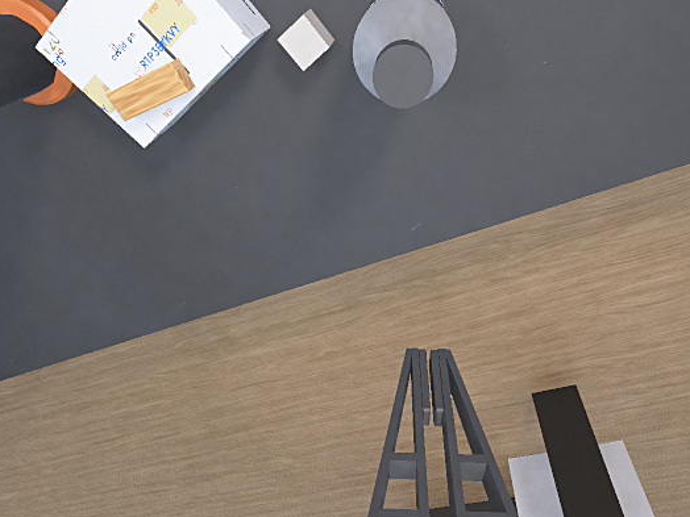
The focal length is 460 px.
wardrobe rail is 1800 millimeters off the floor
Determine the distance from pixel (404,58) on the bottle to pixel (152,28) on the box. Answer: 227 millimeters
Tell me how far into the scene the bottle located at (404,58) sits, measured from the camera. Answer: 221 millimeters
